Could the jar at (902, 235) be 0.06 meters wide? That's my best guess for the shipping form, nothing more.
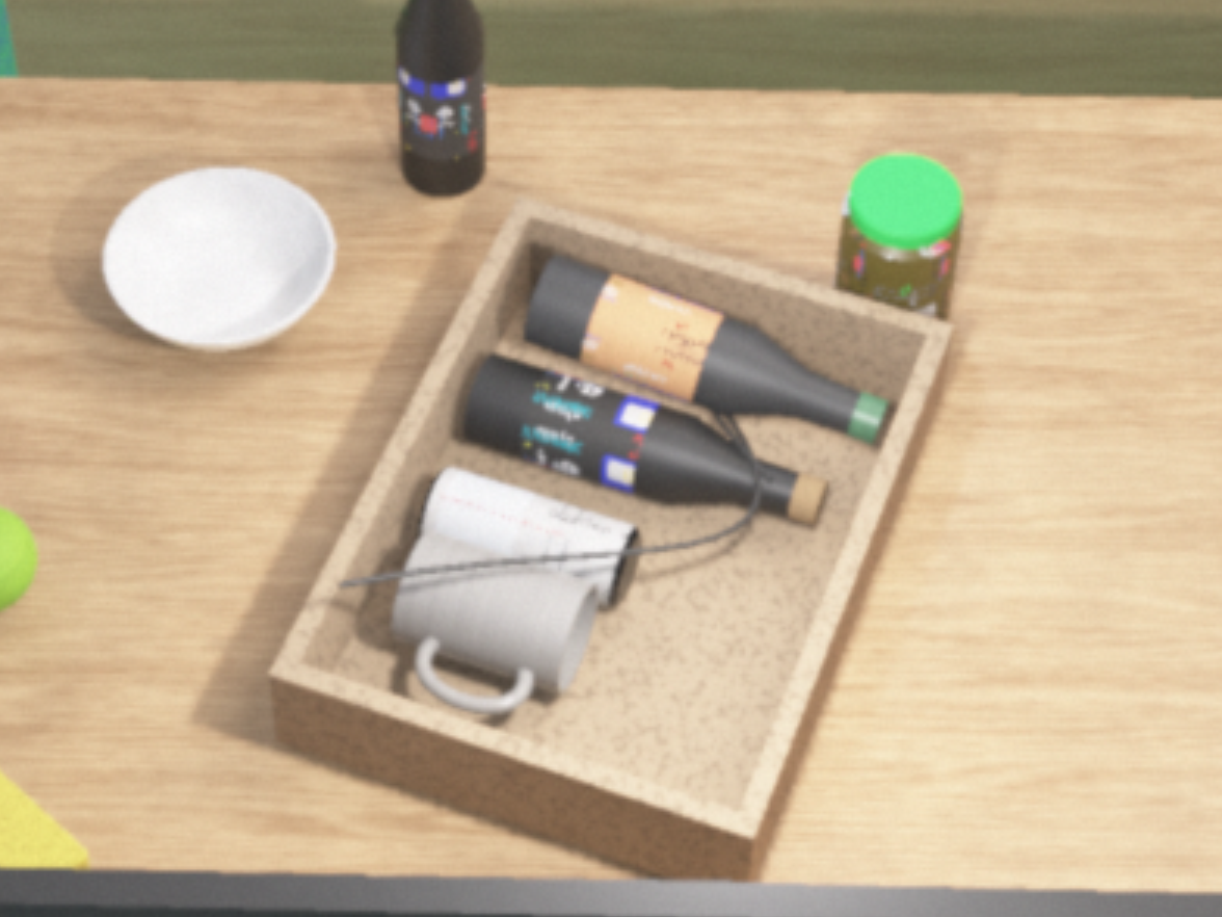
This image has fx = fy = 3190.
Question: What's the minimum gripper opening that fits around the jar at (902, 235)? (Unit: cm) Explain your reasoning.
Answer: Depth ~ 205.8 cm
Edges: (843, 224), (957, 242)
Span in pixels = sqrt((957 - 843)**2 + (242 - 224)**2) = 115 px
True span = depth * span in pixels / focal length = 205.8 * 115 / 3190 = 7.4 cm
